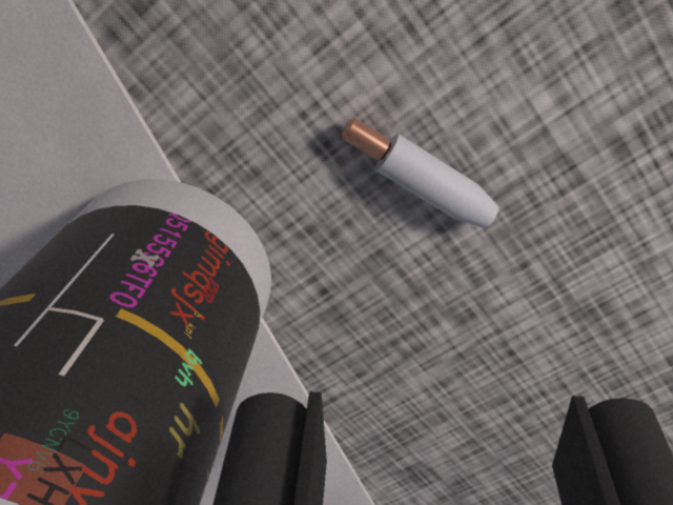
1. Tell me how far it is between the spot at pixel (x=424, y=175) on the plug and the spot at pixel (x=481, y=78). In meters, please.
roughly 0.025 meters
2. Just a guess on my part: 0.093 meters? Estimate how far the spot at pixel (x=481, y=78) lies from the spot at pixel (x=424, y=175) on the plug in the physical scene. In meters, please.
roughly 0.025 meters
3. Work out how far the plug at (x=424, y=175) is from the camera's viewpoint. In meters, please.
roughly 0.135 meters
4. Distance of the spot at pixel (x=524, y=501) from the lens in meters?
roughly 0.199 meters
